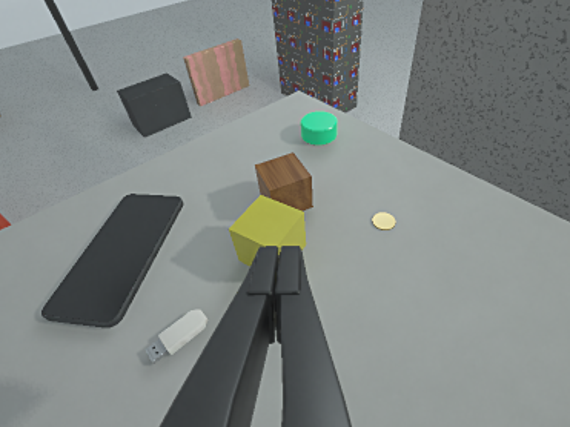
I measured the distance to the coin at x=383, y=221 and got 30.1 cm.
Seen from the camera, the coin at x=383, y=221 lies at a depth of 30.1 cm.
